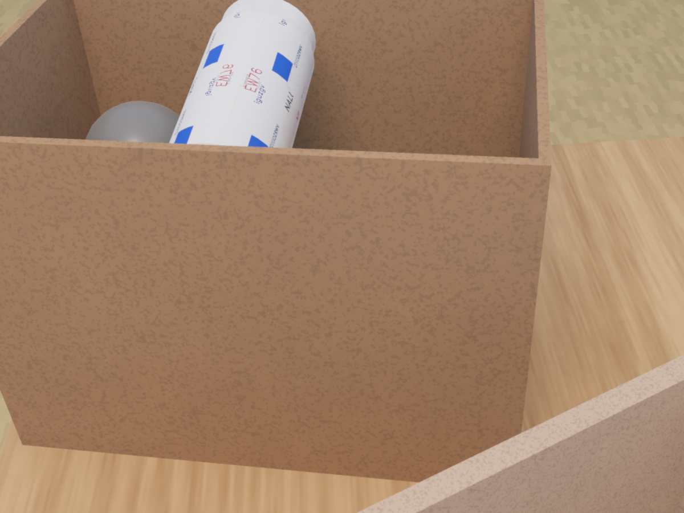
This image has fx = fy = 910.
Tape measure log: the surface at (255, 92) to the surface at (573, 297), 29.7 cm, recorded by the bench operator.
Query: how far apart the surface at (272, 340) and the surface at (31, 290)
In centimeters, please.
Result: 12.9 cm
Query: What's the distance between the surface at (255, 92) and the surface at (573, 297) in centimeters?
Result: 29.7 cm
